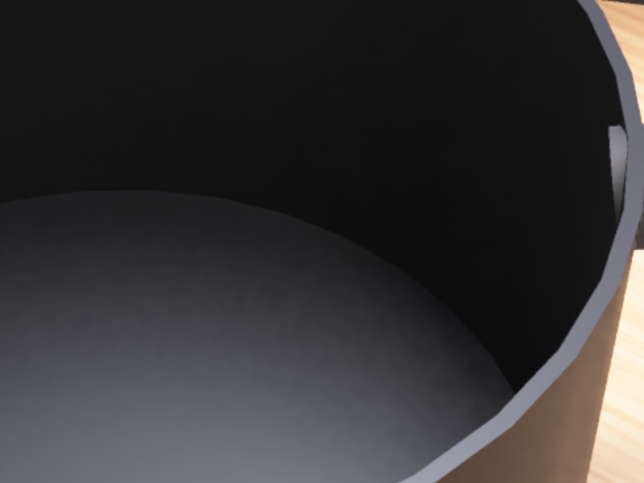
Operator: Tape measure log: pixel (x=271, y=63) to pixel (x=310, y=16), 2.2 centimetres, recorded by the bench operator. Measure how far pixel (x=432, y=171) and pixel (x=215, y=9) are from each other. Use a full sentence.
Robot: Going straight from pixel (x=432, y=171) to pixel (x=215, y=9) covers 7 centimetres.
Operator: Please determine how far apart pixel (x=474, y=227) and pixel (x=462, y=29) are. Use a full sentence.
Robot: Pixel (x=474, y=227) and pixel (x=462, y=29) are 5.7 centimetres apart.
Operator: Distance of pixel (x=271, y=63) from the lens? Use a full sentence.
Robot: The z-distance from the camera to pixel (x=271, y=63) is 55.3 centimetres.
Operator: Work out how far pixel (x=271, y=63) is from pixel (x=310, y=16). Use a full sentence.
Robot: As the crow flies, pixel (x=271, y=63) to pixel (x=310, y=16) is 2.2 centimetres.
